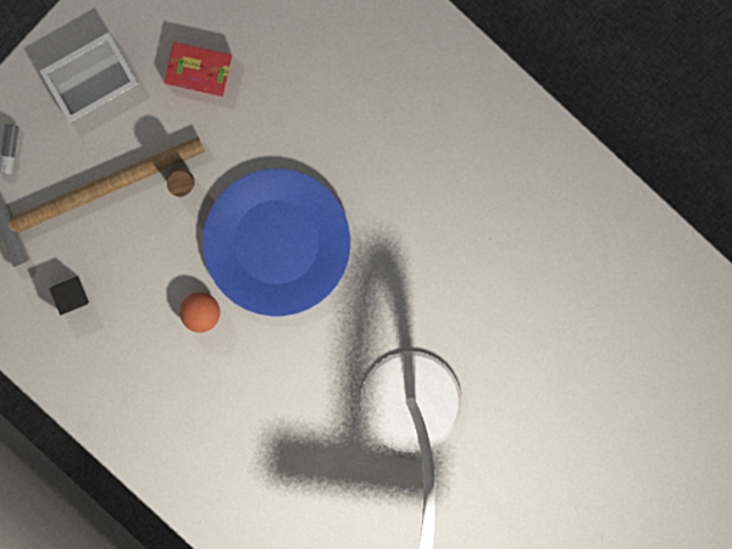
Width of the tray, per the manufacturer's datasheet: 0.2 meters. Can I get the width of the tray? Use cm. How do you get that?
True size = 20.0 cm, as given
No estimate is needed, so the answer is 20.0 cm.
